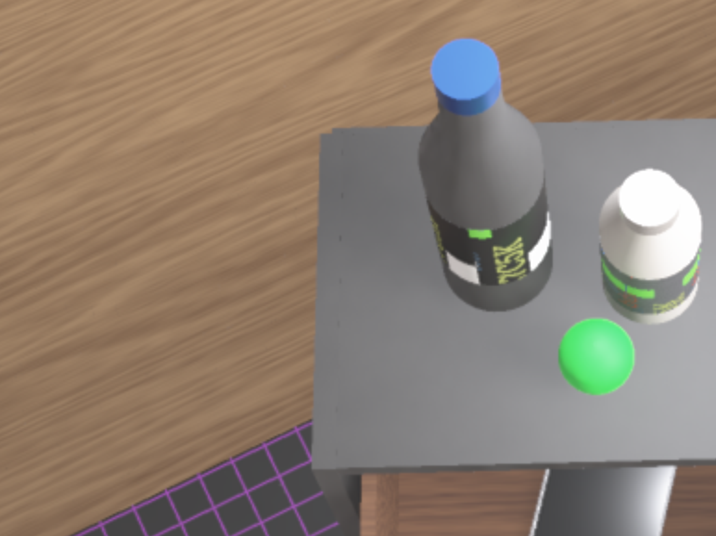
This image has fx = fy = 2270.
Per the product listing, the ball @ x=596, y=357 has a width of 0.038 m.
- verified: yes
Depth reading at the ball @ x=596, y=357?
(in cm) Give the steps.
Actual size ≈ 3.8 cm (your figure)
Edge pixels: (559, 357), (633, 357)
Size in pixels = 633 - 559 = 74 px
Depth = focal length · actual size / size in pixels = 2270 · 3.8 / 74 = 116.6 cm
